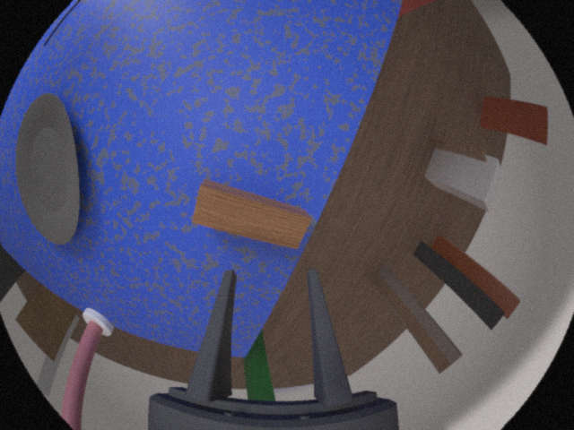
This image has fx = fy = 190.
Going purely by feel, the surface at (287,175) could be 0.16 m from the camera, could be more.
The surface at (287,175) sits 0.22 m from the camera.
